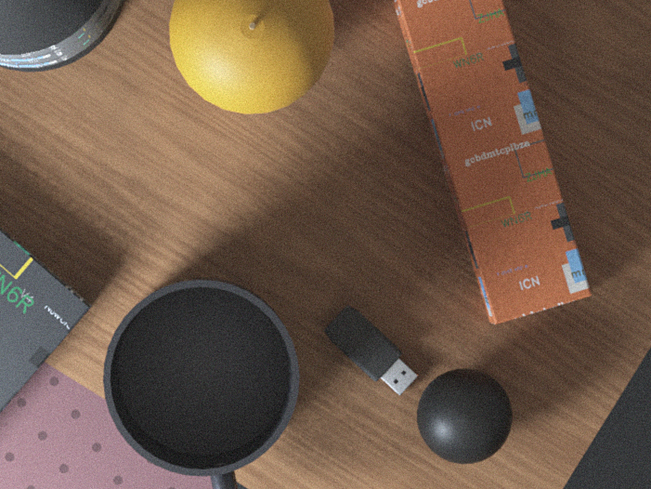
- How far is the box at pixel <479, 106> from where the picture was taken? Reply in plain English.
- Close to 1.6m.
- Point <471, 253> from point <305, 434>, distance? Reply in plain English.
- The distance is about 0.1m.
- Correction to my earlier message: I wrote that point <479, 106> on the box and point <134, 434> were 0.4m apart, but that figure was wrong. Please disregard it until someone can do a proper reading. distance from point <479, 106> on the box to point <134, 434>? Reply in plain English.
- Somewhere around 0.2m.
